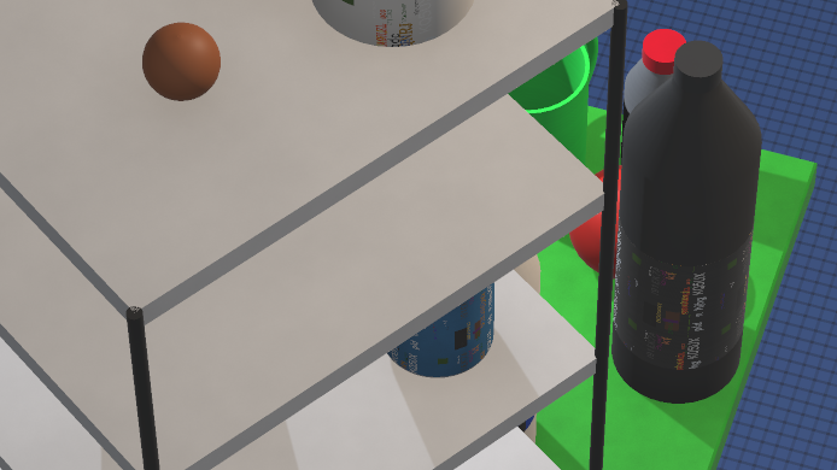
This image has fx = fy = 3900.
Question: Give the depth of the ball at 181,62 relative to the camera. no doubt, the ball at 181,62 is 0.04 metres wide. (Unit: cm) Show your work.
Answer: Real size ≈ 4.0 cm, as given
Edge pixels: (142, 62), (220, 62)
Size in the image = 220 − 142 = 78 px
Distance = focal length × real size / size in the image = 3900 × 4.0 / 78 = 200.0 cm
